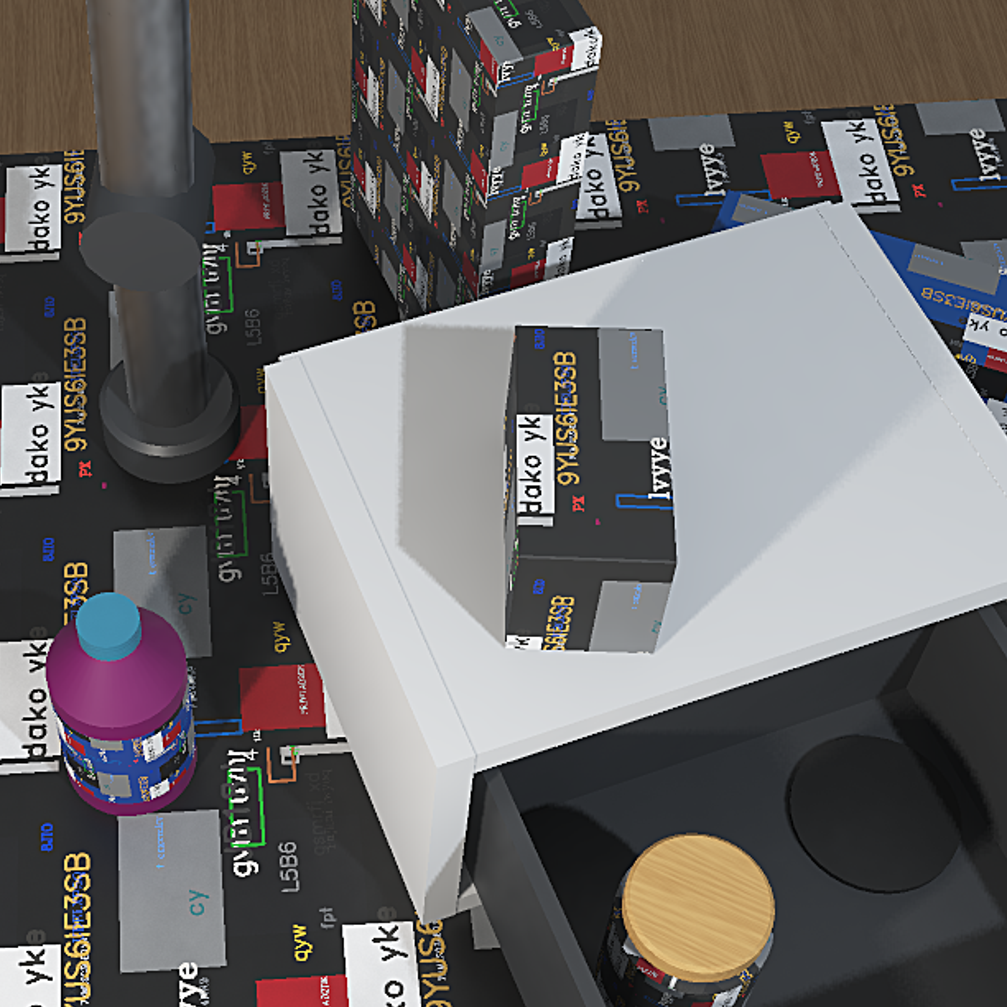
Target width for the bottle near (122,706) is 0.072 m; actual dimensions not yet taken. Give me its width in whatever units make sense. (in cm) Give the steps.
Depth ≈ 99.5 cm
Edges: (55, 717), (187, 691)
Apparent size = √((187 − 55)² + (717 − 691)²) = 135 px
Focal length ≈ 2070 px
True size = depth × apparent size ÷ focal length = 99.5 × 135 ÷ 2070 = 6.5 cm
